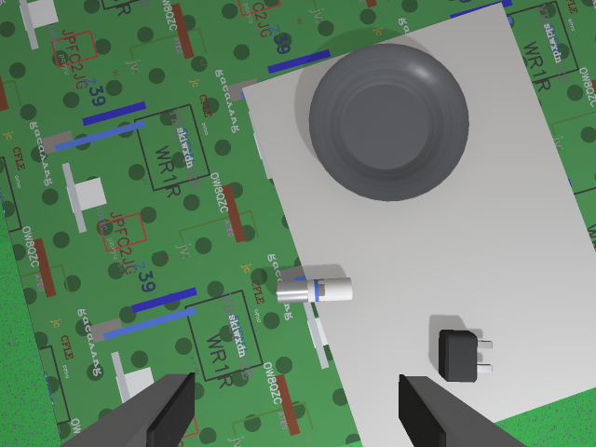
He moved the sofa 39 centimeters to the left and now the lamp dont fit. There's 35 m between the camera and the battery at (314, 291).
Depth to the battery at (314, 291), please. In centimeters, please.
That 35 m doesn't fit this picture. I'd estimate 34.7 centimeters.
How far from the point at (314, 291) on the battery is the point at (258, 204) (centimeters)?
10.1 centimeters.
